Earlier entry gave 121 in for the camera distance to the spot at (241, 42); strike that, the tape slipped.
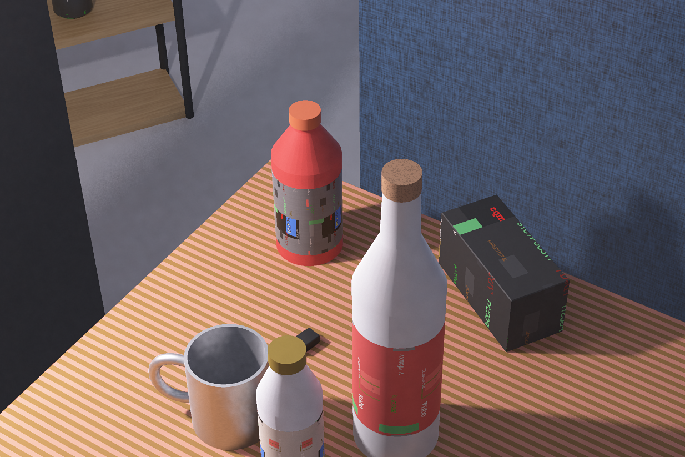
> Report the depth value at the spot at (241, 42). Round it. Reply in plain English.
The spot at (241, 42) is at a depth of 113 in.
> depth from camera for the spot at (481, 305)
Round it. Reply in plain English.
The distance between the lens and the spot at (481, 305) is 51 in.
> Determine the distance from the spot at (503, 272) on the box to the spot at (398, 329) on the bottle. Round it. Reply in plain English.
Between the spot at (503, 272) on the box and the spot at (398, 329) on the bottle, the distance is 9 in.
